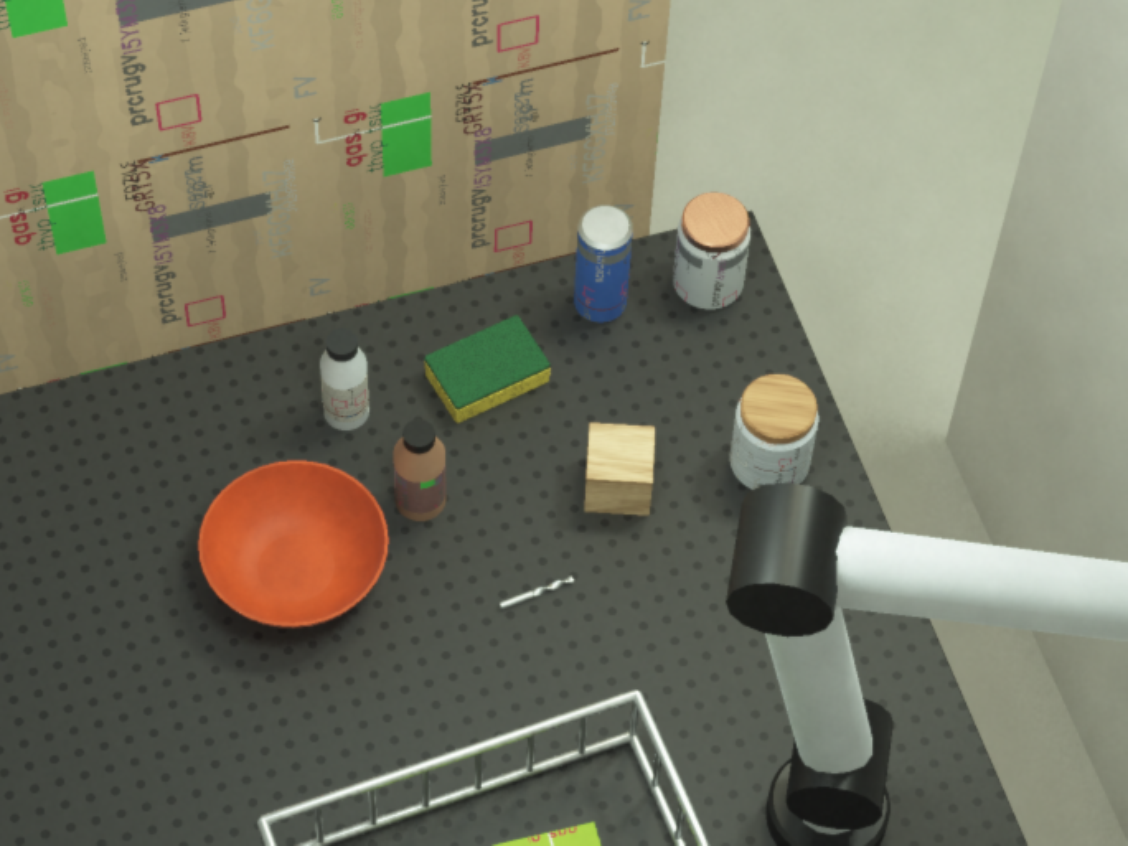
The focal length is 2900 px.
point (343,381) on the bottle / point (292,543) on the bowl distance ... 0.16 meters
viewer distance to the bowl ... 2.76 meters
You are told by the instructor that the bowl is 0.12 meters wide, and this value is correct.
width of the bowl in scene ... 0.12 meters
